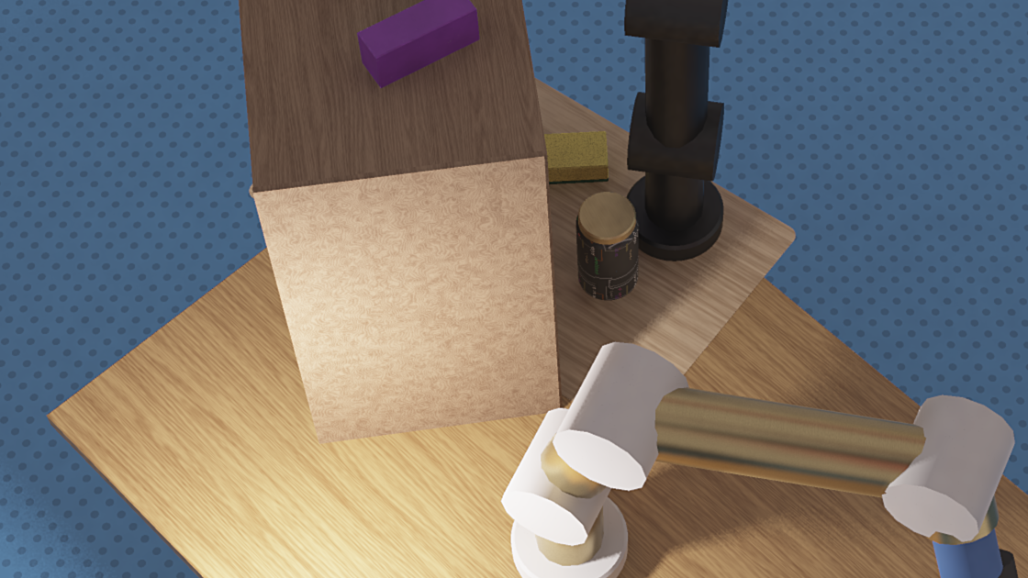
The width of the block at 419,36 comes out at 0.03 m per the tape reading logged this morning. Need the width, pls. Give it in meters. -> 0.03 m
